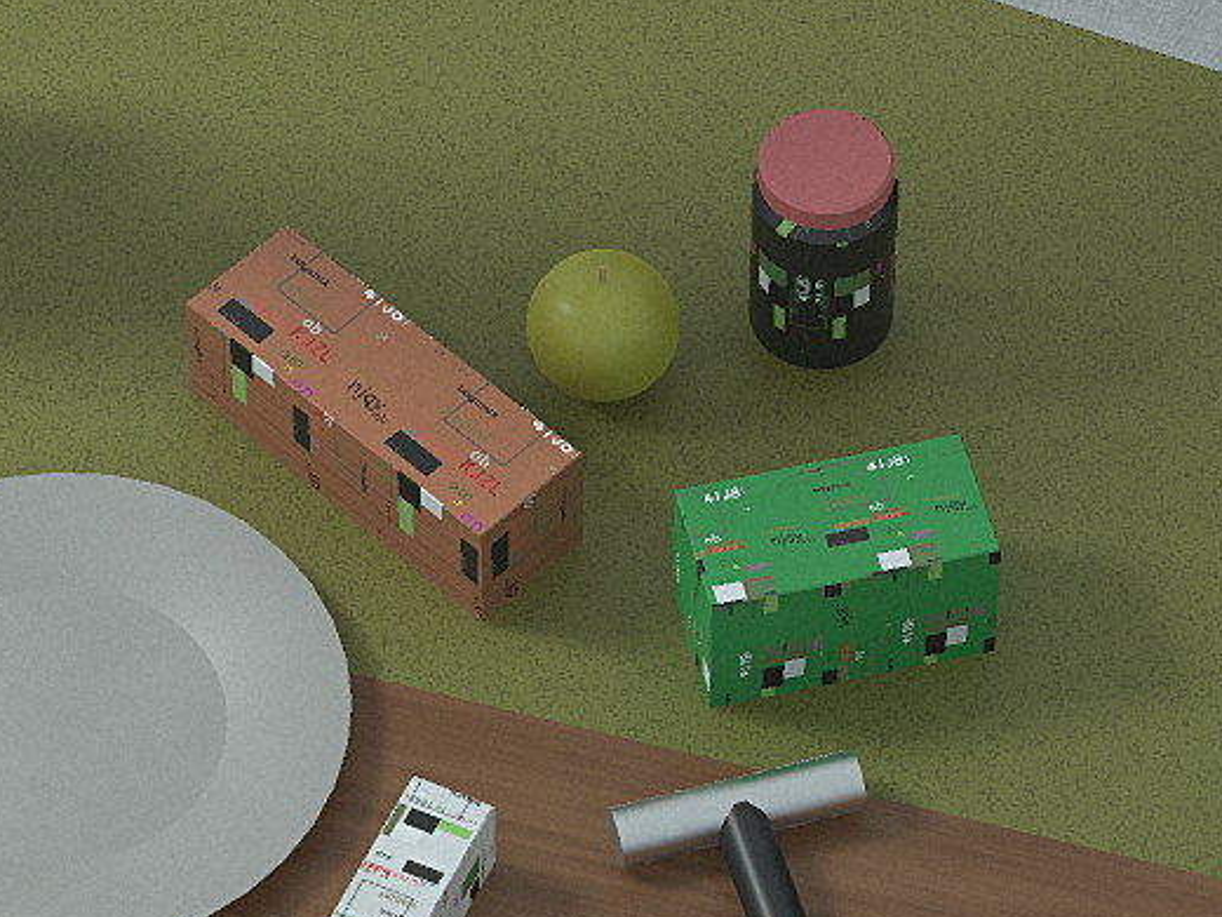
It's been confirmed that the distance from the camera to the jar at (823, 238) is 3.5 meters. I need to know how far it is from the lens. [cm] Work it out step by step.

Distance from the camera: about 350.0 cm (given)
So the depth is 350.0 cm.
